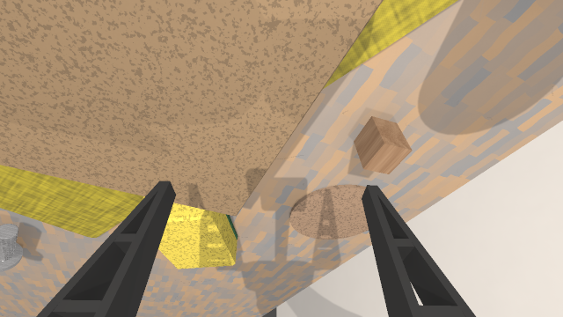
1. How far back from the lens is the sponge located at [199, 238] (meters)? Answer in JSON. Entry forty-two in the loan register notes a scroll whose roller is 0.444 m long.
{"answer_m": 0.223}
